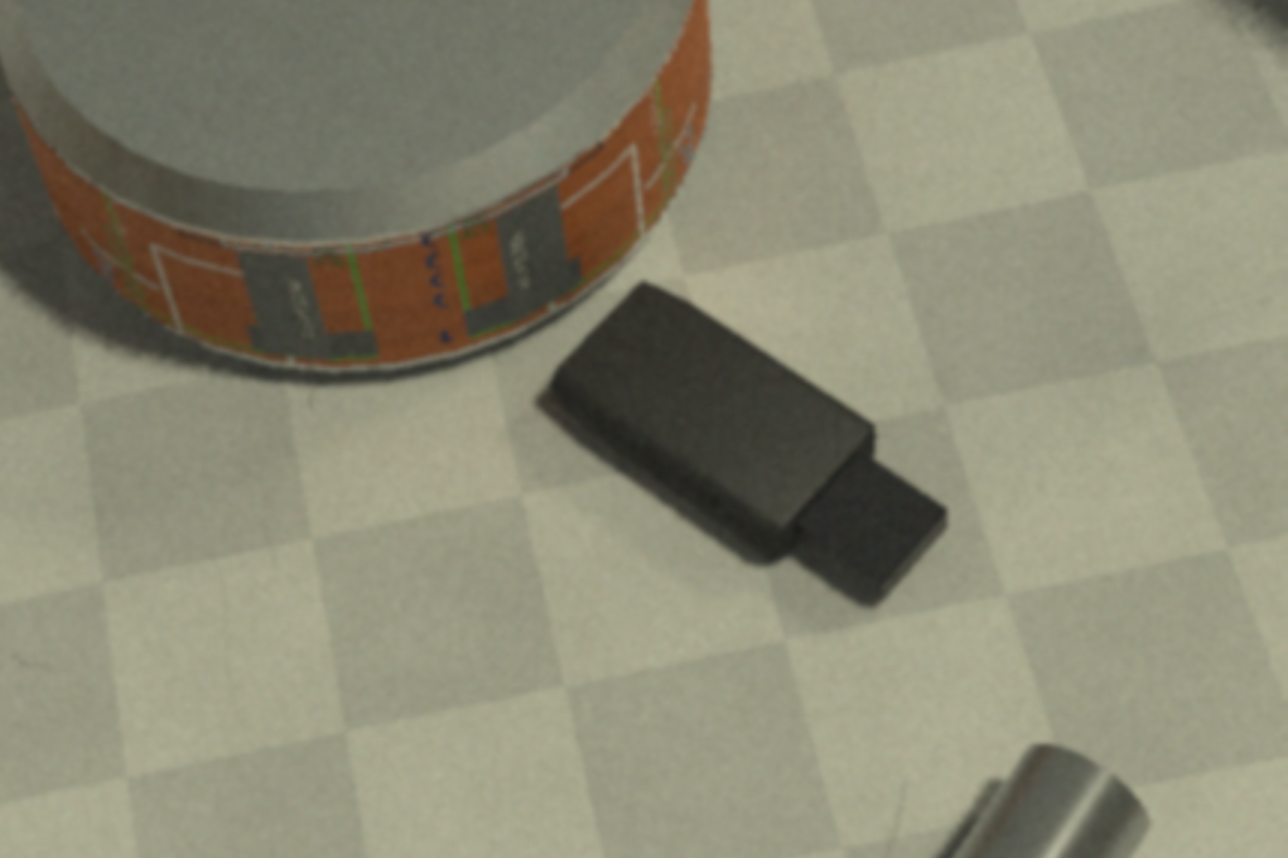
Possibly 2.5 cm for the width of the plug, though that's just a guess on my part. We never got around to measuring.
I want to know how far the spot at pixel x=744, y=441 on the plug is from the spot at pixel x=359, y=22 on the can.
The 3D distance between the spot at pixel x=744, y=441 on the plug and the spot at pixel x=359, y=22 on the can comes to 6.4 cm.
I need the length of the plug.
The longest visible dimension of the plug is 4.5 cm.
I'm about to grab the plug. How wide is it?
The physical width of the plug comes out to 1.9 cm.
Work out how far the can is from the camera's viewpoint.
The camera sees the can at a depth of 34.3 cm.
